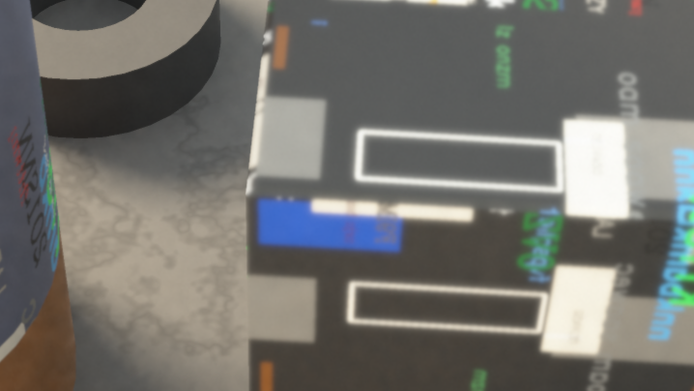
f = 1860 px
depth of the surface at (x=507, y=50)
21.4 cm
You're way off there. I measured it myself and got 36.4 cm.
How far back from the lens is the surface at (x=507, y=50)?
36.4 cm
